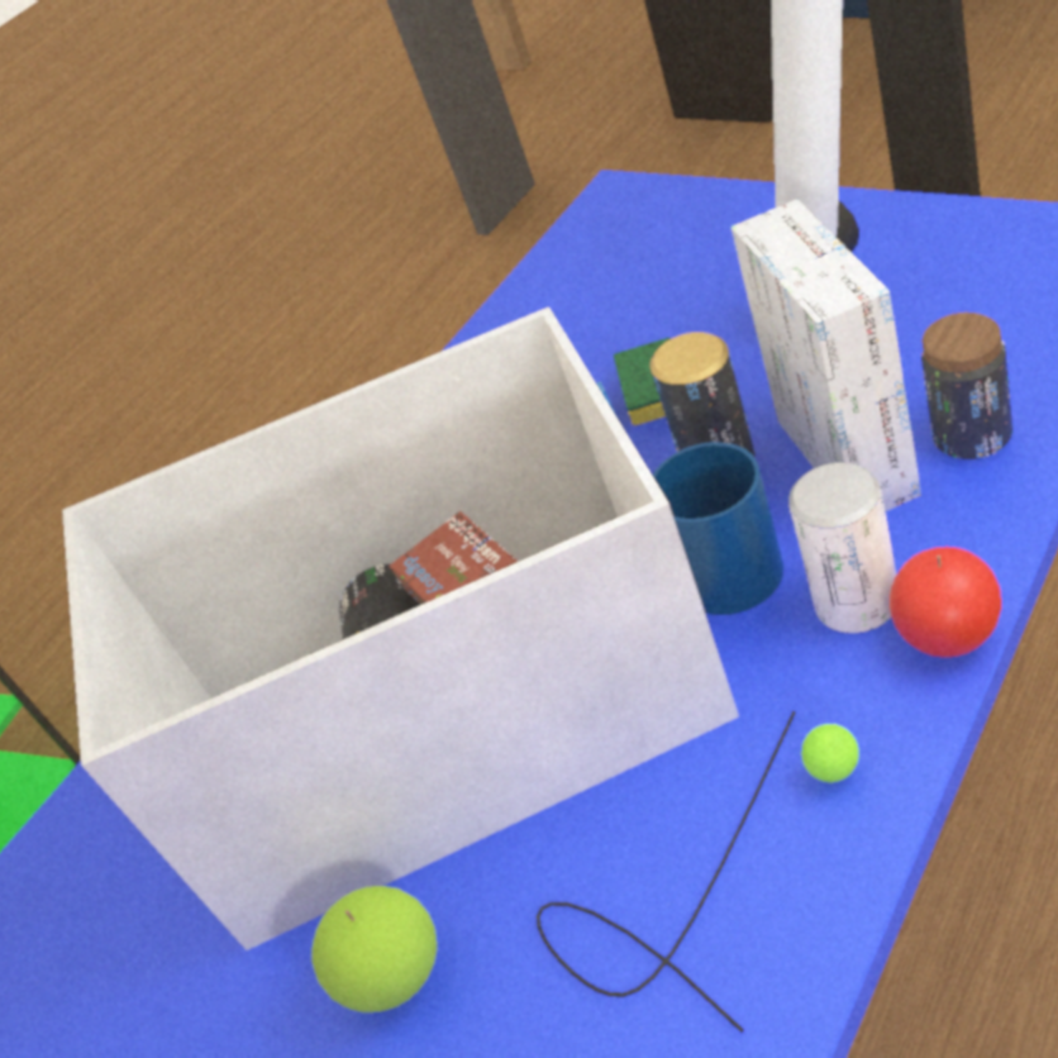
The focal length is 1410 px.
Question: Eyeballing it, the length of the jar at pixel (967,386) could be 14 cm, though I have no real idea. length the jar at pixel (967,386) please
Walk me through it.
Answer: Depth ≈ 114.5 cm
Edge pixels: (959, 312), (974, 459)
Span in the image = √((974 - 959)² + (459 - 312)²) = 148 px
Real span = depth · span in the image / focal length = 114.5 · 148 / 1410 = 12.0 cm
